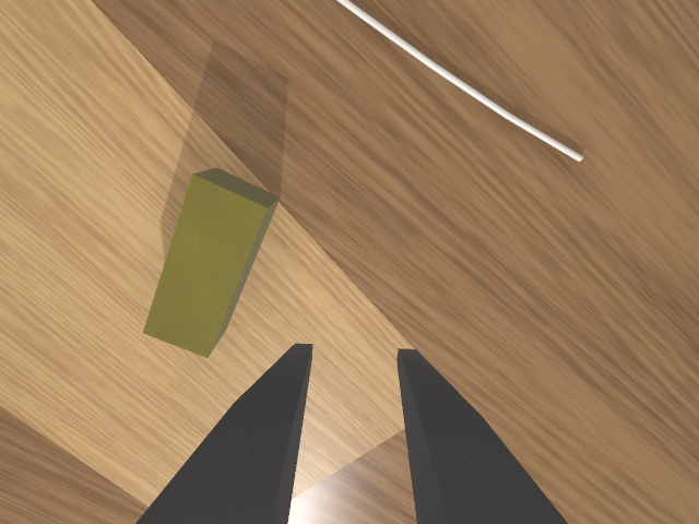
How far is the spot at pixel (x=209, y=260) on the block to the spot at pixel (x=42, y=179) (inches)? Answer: 5.1
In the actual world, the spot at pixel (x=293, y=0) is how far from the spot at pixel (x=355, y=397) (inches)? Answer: 10.8
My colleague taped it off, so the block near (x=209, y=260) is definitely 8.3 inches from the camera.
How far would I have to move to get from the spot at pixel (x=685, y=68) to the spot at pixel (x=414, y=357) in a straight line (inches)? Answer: 9.1
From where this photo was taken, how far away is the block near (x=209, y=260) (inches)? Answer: 8.3
